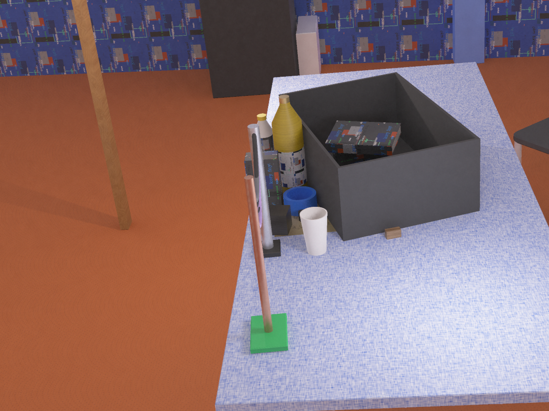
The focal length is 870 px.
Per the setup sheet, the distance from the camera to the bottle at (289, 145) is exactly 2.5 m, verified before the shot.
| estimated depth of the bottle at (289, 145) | 2.5 m |
